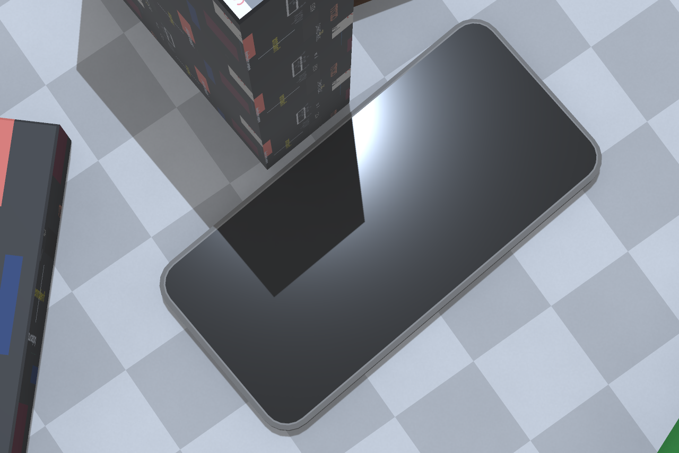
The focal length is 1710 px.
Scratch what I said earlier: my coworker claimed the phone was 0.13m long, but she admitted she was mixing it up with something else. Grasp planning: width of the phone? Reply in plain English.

Somewhere near 0.068m.

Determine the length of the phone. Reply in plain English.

Maybe 0.14m.

